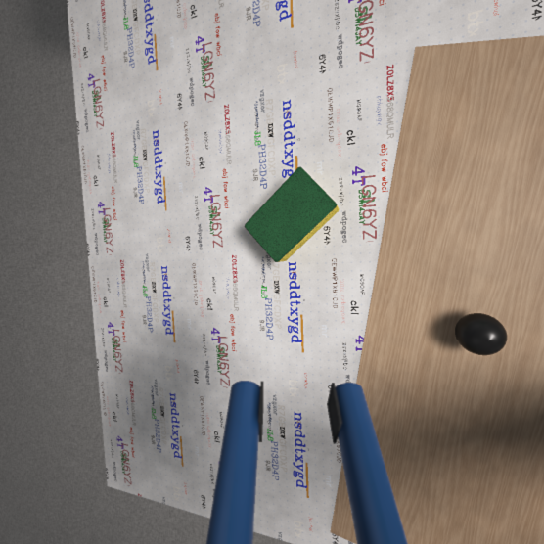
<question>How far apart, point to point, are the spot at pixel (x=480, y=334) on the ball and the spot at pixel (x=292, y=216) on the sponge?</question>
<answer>About 209 millimetres.</answer>
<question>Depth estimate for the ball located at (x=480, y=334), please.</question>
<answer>About 238 millimetres.</answer>
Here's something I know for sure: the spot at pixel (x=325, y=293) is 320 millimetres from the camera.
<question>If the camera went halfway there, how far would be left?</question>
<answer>160 millimetres.</answer>
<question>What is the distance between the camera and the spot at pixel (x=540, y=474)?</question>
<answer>About 264 millimetres.</answer>
